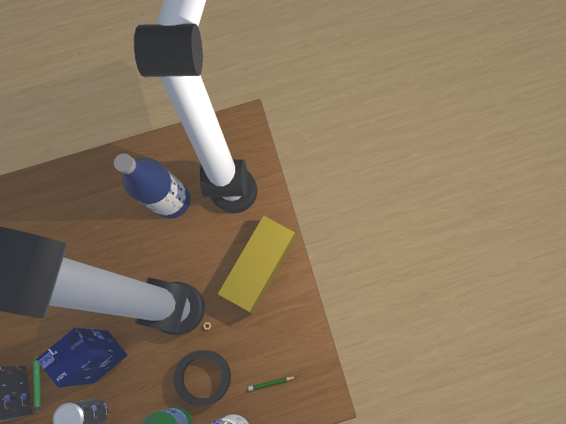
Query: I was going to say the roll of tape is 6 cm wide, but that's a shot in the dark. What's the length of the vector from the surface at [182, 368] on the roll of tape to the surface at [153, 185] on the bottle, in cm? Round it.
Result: The distance is about 36 cm.
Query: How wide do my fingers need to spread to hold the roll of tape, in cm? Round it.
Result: Probably around 11 cm.
